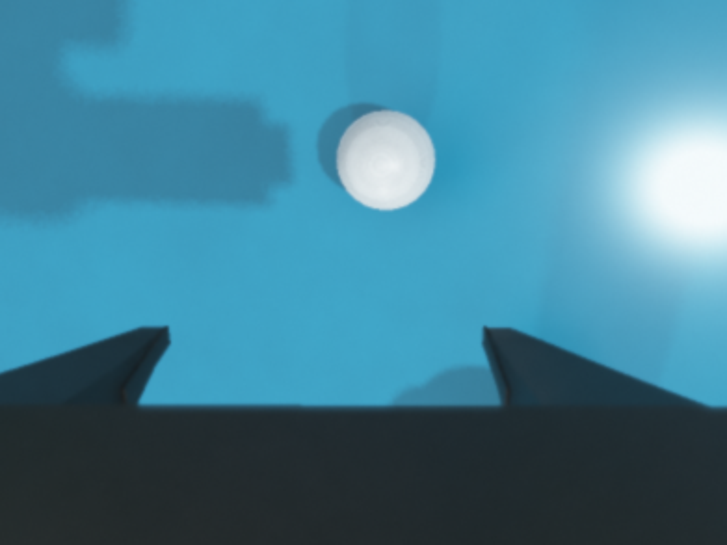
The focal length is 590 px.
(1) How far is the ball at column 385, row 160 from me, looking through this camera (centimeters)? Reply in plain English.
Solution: Depth: 23.7 cm.
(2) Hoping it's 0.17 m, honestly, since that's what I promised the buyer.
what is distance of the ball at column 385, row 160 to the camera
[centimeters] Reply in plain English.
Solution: It's about 23.7 cm away.
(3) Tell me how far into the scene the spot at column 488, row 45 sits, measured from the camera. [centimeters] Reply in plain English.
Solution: Depth: 26 cm.
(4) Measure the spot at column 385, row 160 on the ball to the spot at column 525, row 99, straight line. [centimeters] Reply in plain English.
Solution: Roughly 7.7 cm in a straight line.
